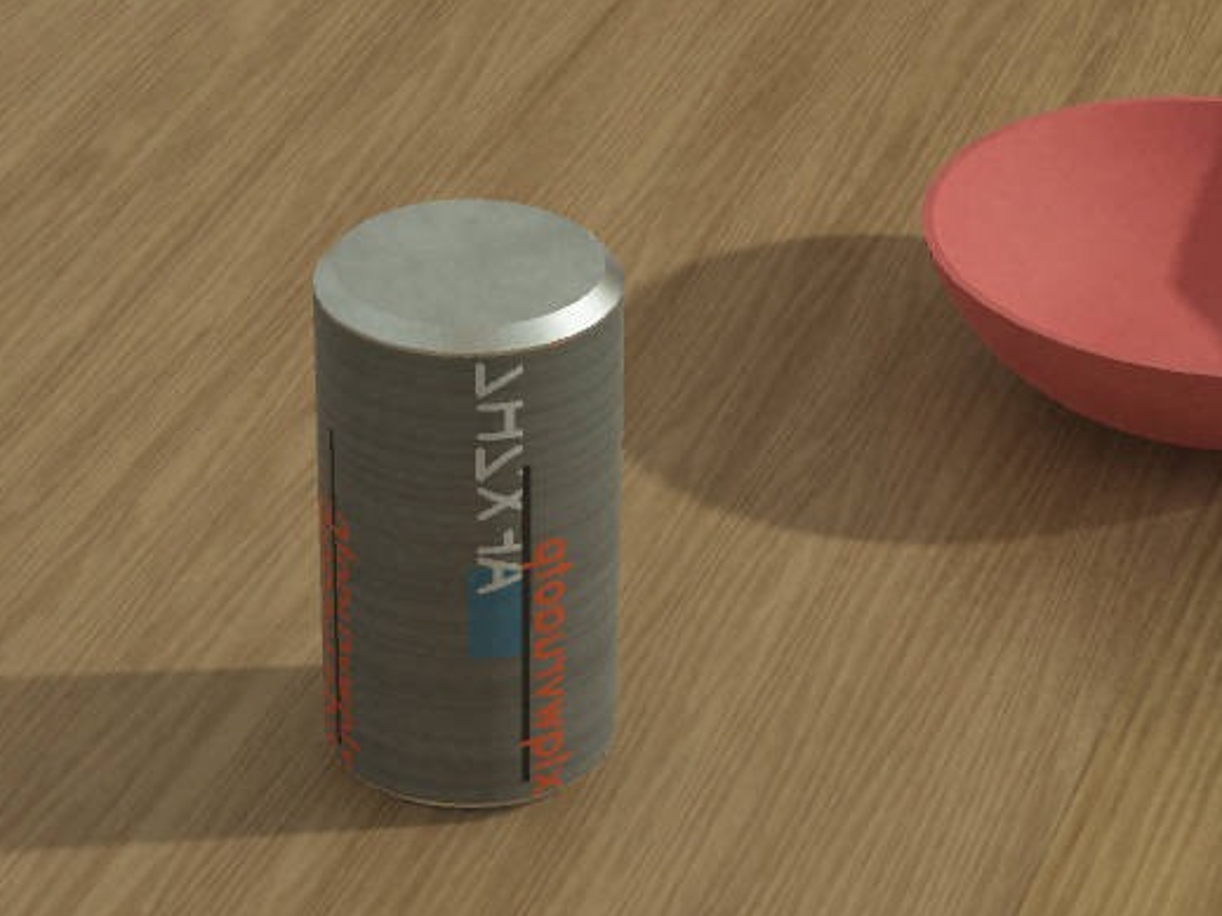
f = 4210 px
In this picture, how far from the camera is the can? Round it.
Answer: 88 centimeters.
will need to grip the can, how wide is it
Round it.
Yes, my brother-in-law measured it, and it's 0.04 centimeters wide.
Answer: Roughly 6 centimeters. The 0.04 centimeters figure must have the wrong number or unit.
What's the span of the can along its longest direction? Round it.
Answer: 13 centimeters.
